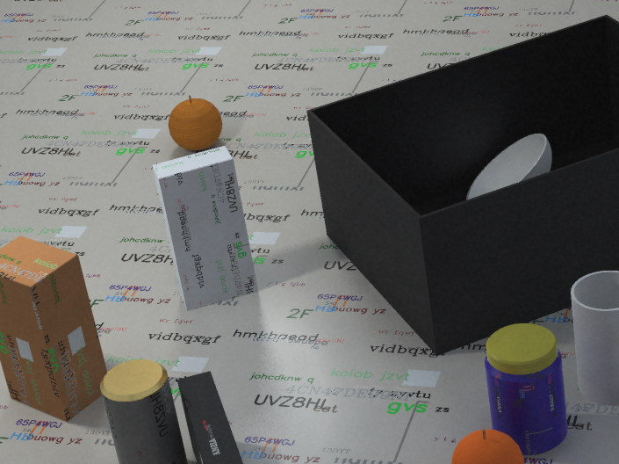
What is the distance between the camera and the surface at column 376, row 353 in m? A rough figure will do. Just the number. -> 1.8
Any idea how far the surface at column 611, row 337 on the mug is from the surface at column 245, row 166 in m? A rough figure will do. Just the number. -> 0.7
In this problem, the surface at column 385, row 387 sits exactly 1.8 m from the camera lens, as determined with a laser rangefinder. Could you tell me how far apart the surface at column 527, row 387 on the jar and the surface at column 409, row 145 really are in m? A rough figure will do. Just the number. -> 0.5
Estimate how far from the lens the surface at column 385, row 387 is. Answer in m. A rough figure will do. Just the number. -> 1.8
